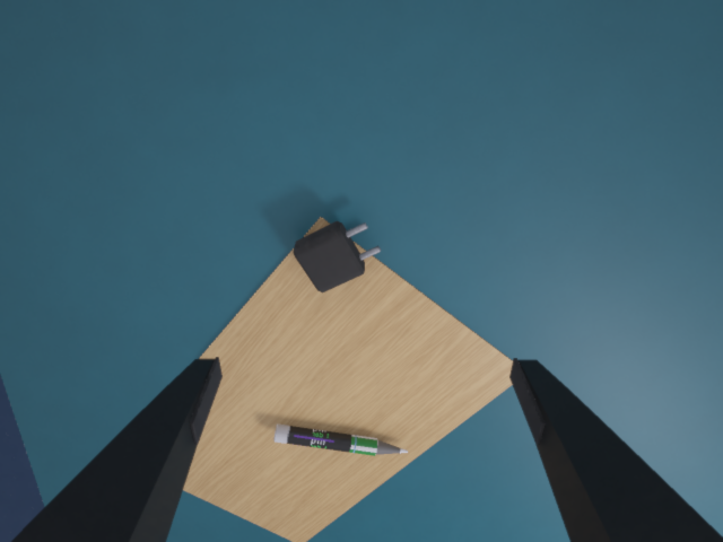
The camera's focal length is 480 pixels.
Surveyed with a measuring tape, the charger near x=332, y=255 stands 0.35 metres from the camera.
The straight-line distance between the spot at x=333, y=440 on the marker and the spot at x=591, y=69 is 0.37 metres.
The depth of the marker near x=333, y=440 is 0.46 metres.
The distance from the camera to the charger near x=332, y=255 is 0.35 metres.
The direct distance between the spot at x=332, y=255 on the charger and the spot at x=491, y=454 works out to 0.29 metres.
